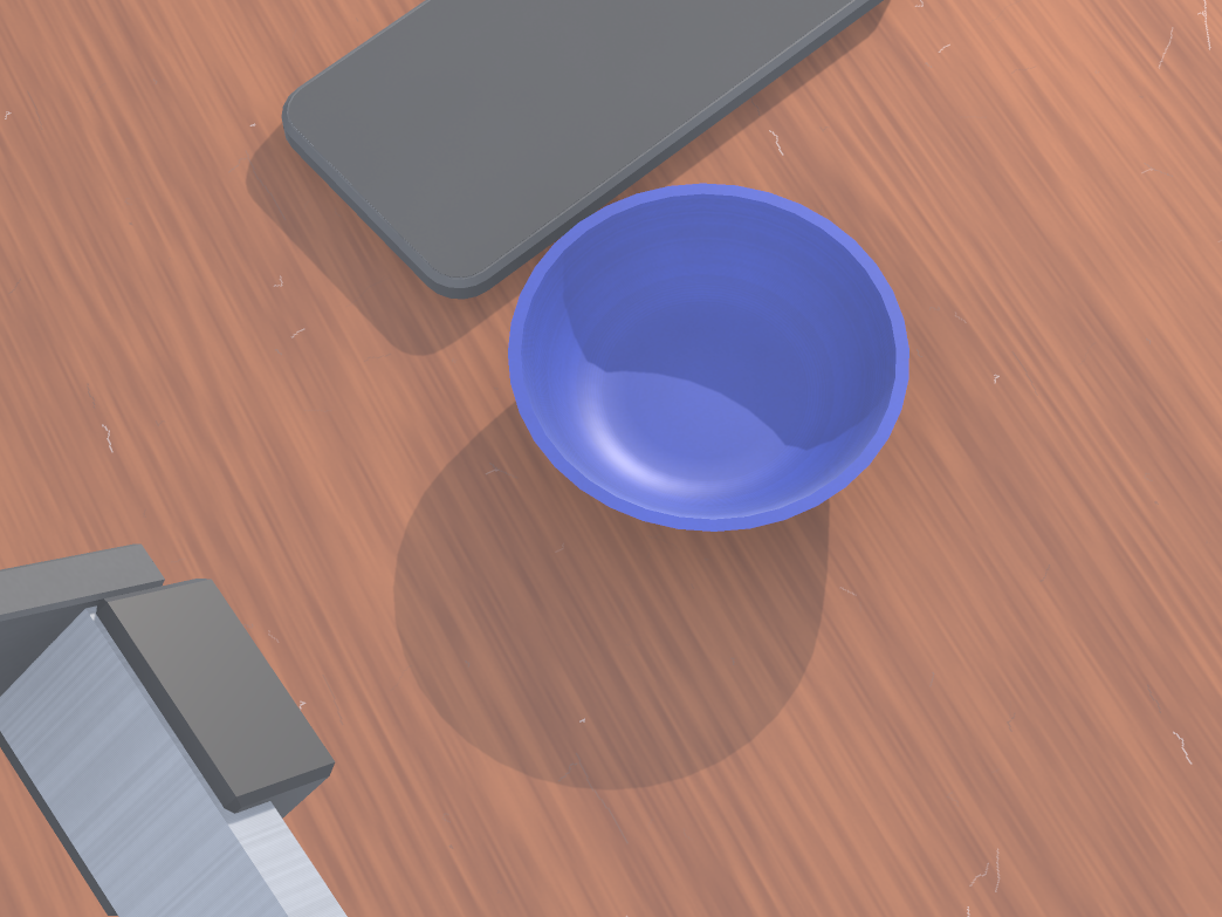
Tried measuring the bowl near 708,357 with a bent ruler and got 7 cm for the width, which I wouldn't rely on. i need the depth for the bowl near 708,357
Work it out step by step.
True span ≈ 9.1 cm
Edge pixels: (508, 357), (908, 357)
Span in the image = 908 − 508 = 400 px
Focal length ≈ 2400 px
Distance from the camera = focal length × true span / span in the image = 2400 × 9.1 / 400 = 54.6 cm
